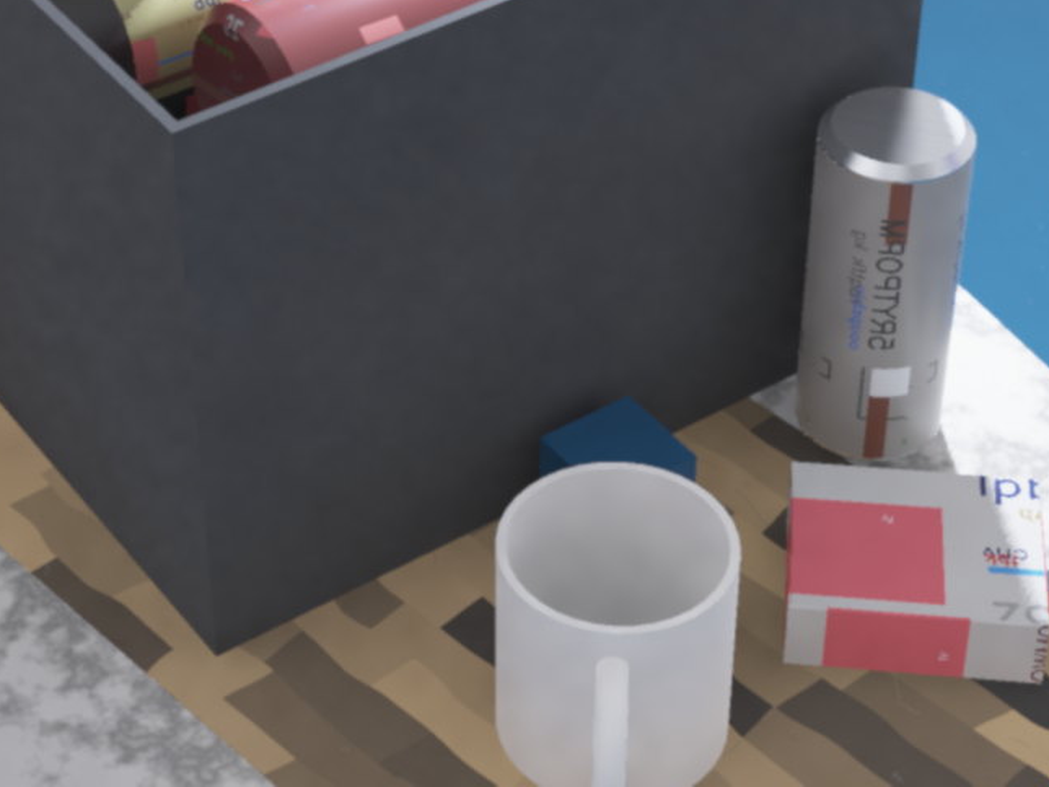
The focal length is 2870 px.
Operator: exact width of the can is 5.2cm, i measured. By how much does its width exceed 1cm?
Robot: 4.2cm
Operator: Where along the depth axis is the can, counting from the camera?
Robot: 98.9cm
